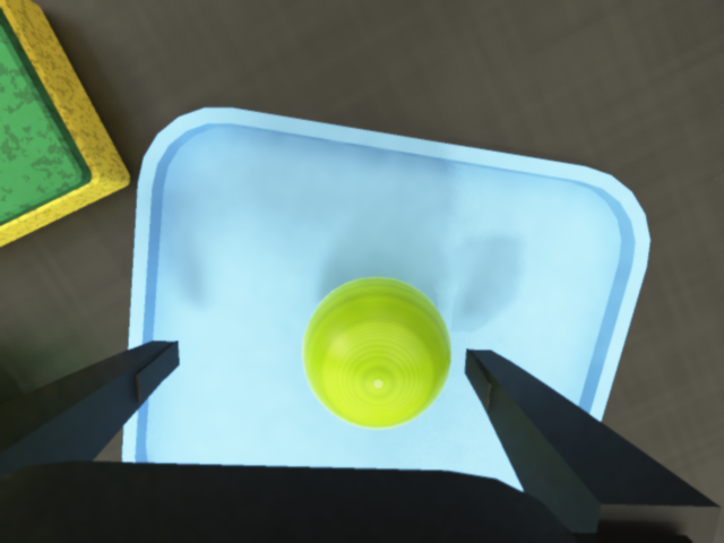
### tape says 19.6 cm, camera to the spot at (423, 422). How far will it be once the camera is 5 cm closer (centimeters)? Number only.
14.6

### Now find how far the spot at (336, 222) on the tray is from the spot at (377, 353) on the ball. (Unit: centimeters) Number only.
7

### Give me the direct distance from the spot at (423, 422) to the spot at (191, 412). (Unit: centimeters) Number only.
11.2

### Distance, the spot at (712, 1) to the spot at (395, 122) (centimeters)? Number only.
13.6

